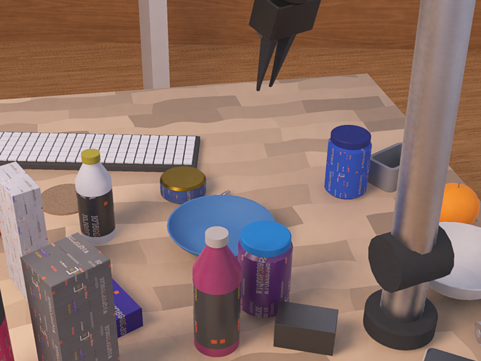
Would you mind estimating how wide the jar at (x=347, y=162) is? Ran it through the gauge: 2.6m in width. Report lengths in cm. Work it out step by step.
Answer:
2.6m can't be right, so I'll go by the picture.
Distance ~ 133.8 cm
Endpoints: (327, 160), (369, 164)
Span in pixels = sqrt((369 - 327)**2 + (164 - 160)**2) = 42 px
Focal length ~ 740 px
Actual span = distance * span in pixels / focal length = 133.8 * 42 / 740 = 7.6 cm
